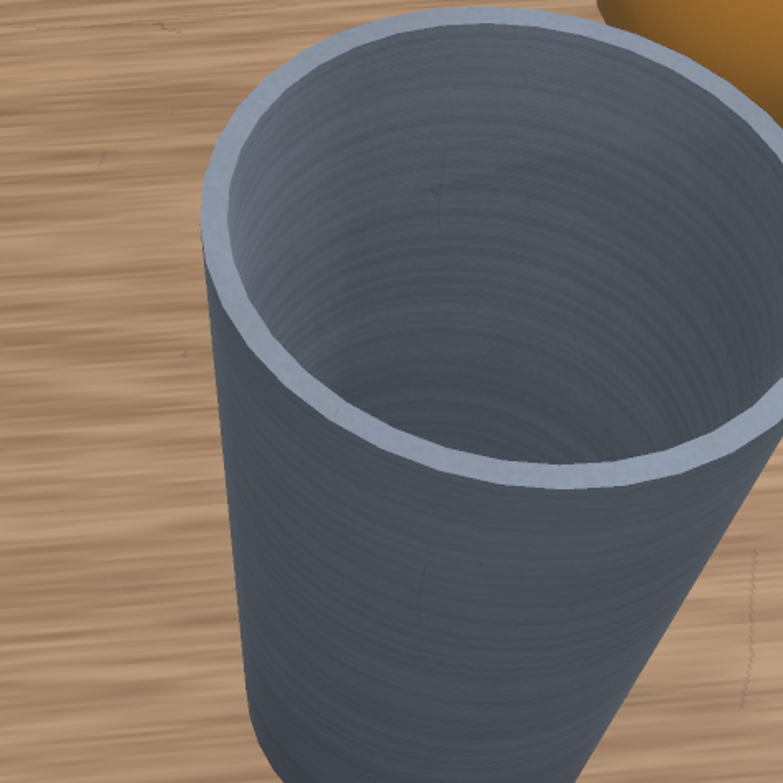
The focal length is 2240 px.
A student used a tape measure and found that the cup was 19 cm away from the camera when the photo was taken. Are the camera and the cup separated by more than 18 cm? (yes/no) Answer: Yes.
